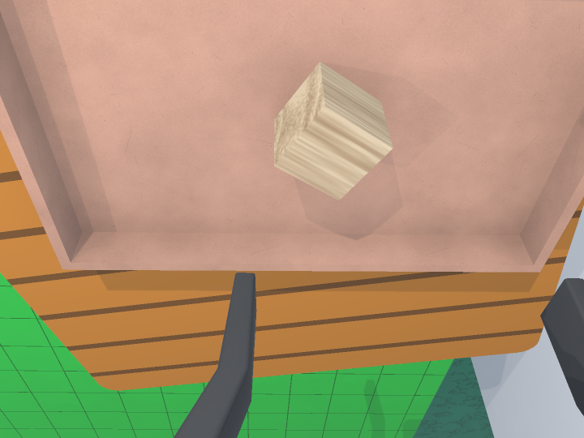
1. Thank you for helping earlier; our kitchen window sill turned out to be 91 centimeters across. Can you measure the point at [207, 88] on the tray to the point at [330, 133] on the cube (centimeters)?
The distance is about 7.3 centimeters.
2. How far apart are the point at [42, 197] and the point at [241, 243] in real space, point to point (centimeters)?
My estimate is 11.9 centimeters.
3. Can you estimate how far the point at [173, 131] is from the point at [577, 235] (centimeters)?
I get 82.1 centimeters.
